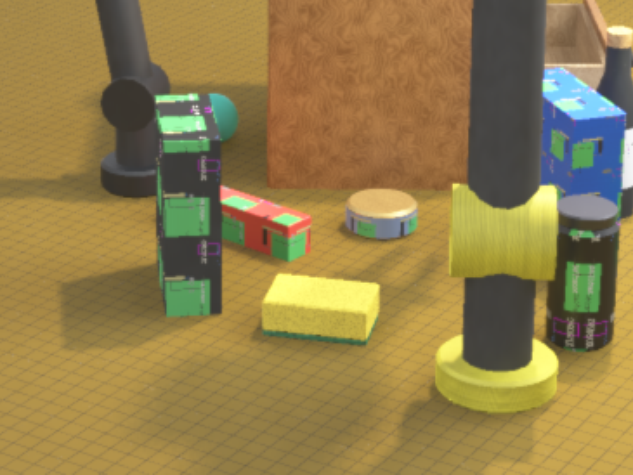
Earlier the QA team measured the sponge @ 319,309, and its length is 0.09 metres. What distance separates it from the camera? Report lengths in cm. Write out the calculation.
Real span = 9.0 cm, as given
Opposite edges: (262, 303), (376, 315)
Apparent span = sqrt((376 - 262)**2 + (315 - 303)**2) = 115 px
Focal length ~ 2140 px
Distance from the camera = focal length * real span / apparent span = 2140 * 9.0 / 115 = 167.5 cm
